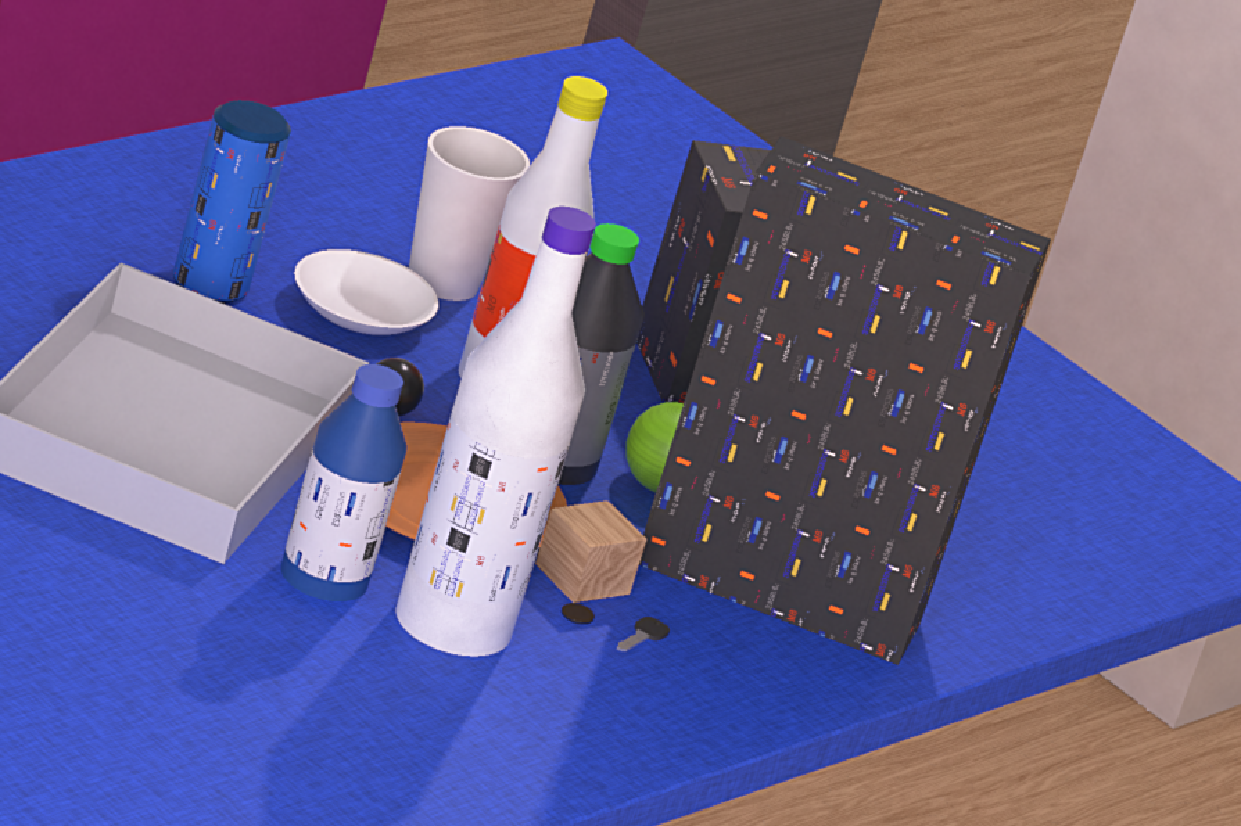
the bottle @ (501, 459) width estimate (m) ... 0.07
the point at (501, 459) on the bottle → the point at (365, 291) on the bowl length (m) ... 0.46
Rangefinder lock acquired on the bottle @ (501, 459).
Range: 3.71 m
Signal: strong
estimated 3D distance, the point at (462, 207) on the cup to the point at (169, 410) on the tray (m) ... 0.31
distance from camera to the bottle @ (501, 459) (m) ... 3.71
